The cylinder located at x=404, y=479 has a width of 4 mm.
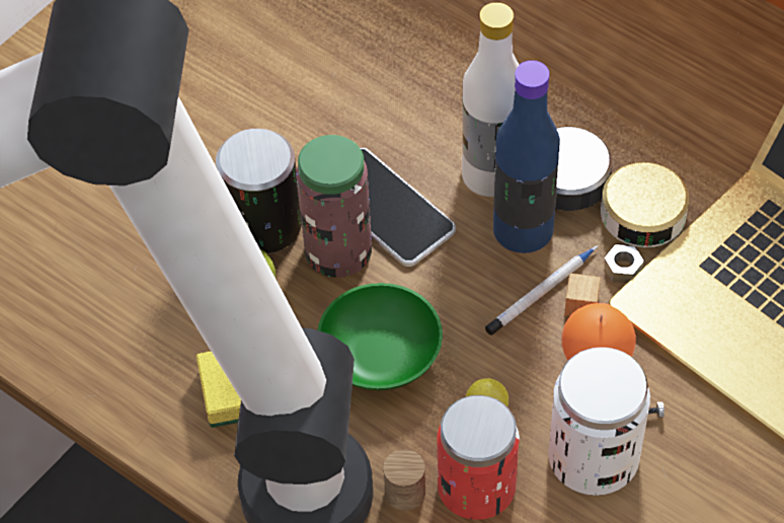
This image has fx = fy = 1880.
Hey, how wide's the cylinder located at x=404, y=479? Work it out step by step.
4 mm can't be right, so I'll go by the picture.
Distance ≈ 165.0 cm
Endpoints: (384, 479), (424, 479)
Size in pixels = 424 − 384 = 40 px
Physical size = distance × size in pixels ÷ focal length = 165.0 × 40 ÷ 1880 = 3.5 cm
